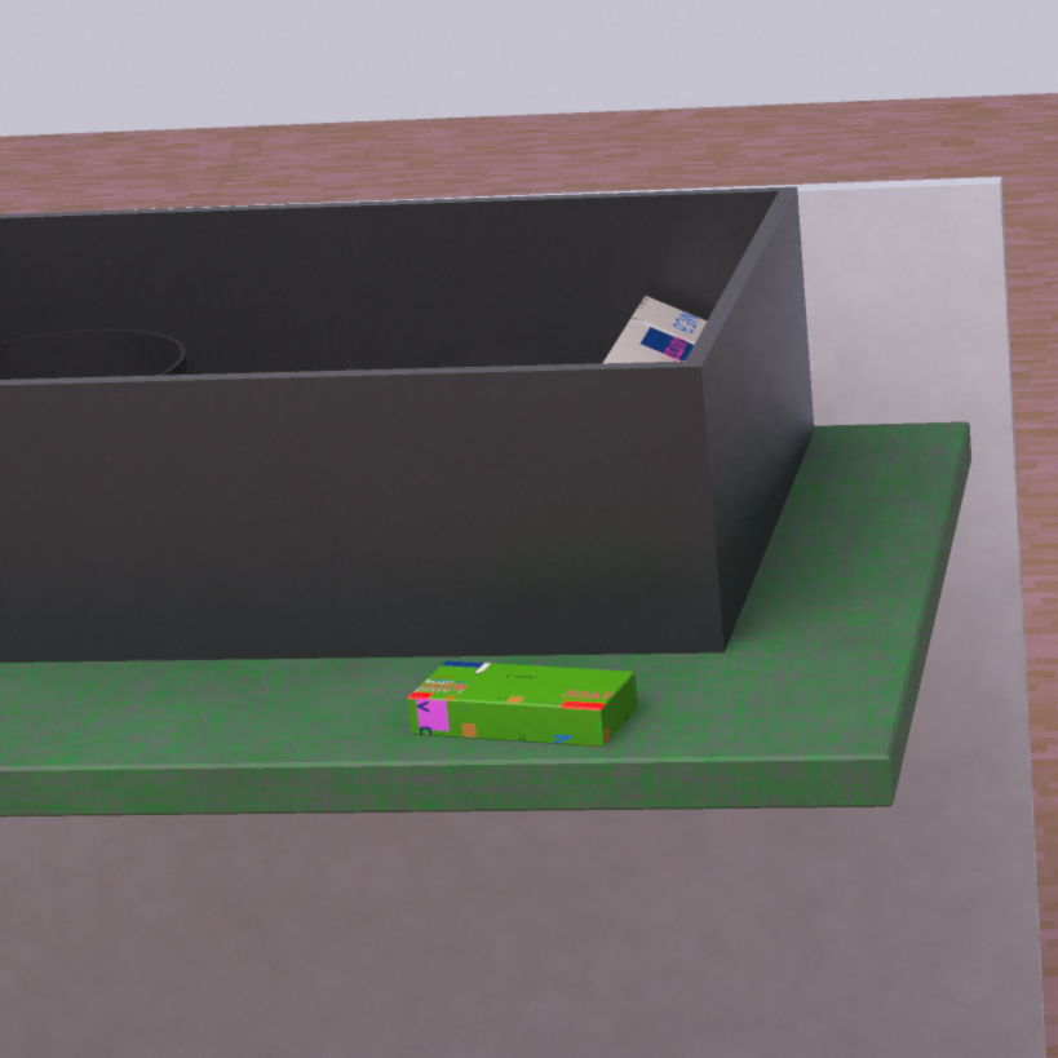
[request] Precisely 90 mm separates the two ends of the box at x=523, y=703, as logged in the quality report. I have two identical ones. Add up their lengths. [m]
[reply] 0.18 metres.
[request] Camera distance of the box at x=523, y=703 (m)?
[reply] 1.34 metres.
